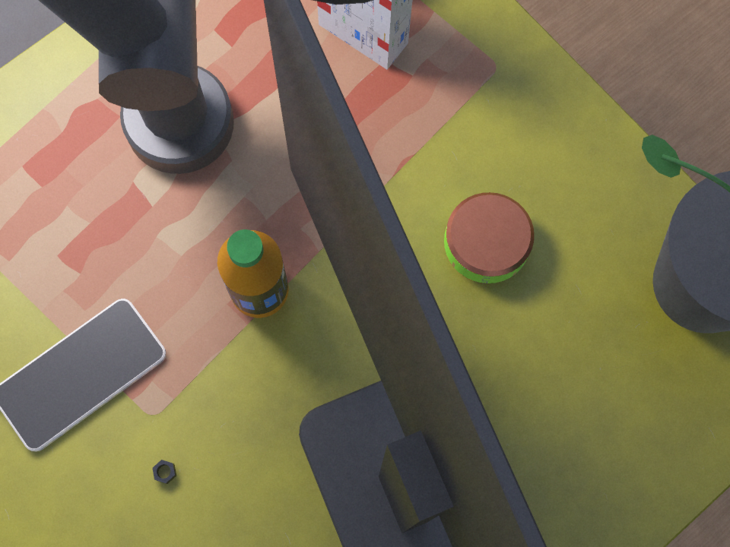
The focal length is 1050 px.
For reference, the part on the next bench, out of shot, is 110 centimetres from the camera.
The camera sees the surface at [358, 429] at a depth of 98 centimetres.
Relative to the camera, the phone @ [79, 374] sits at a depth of 100 centimetres.
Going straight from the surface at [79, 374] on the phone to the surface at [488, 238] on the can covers 41 centimetres.
